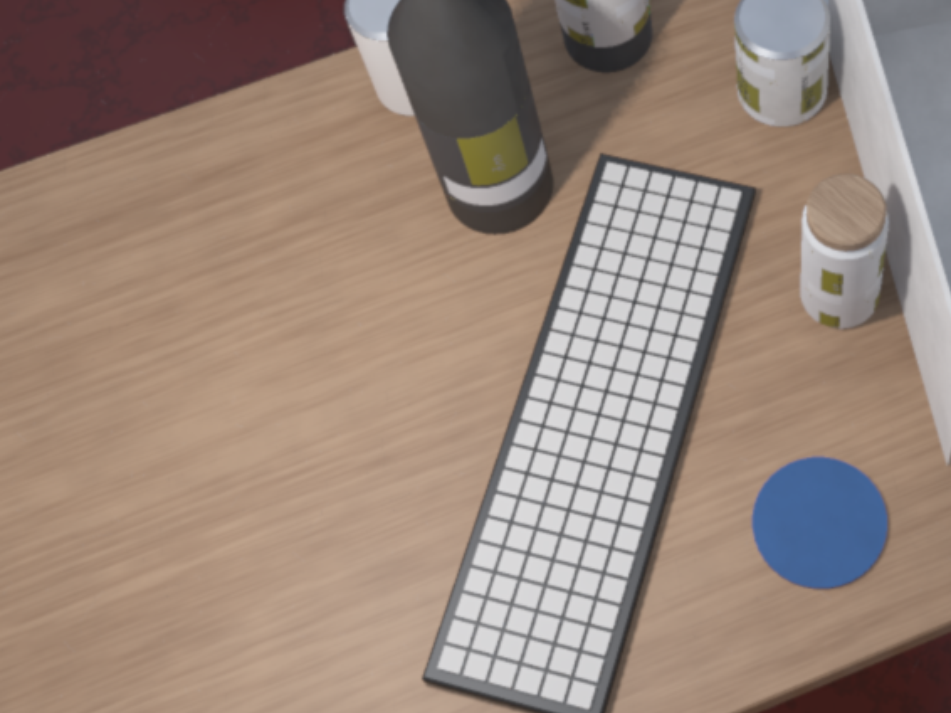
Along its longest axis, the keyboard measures 43 cm.
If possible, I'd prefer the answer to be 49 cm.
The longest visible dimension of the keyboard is 43 cm.
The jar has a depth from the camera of 119 cm.
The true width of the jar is 6 cm.
